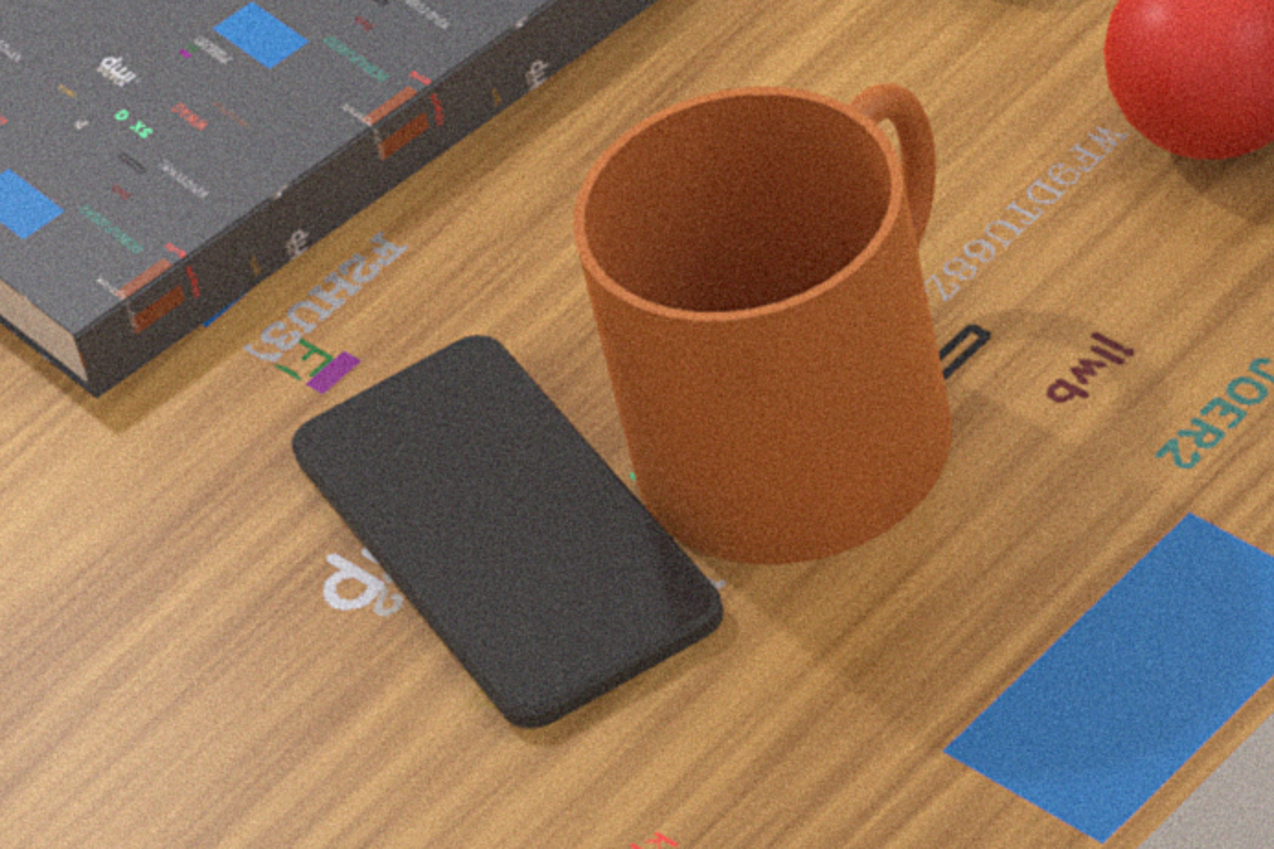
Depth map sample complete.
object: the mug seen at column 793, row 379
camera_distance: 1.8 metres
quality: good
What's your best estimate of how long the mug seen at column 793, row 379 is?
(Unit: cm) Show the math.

Distance from the camera = 180.0 cm (given)
Opposite edges: (748, 87), (777, 564)
Apparent span = sqrt((777 - 748)^2 + (564 - 87)^2) = 478 px
Focal length ≈ 6330 px
Actual span = distance from the camera * apparent span / focal length = 180.0 * 478 / 6330 = 13.6 cm
